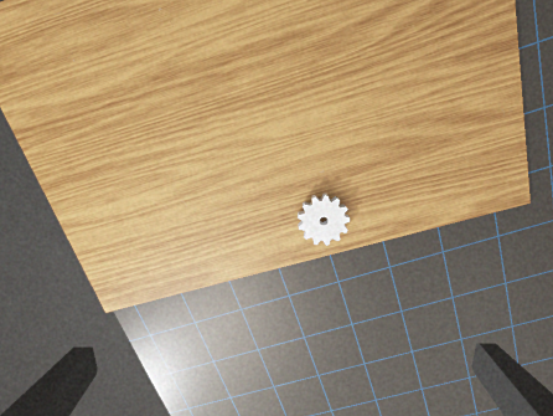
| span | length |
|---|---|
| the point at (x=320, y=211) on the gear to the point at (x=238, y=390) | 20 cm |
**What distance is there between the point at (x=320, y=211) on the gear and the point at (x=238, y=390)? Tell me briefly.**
It's 20 cm.

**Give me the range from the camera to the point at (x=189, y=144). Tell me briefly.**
The camera is 29 cm from the point at (x=189, y=144).

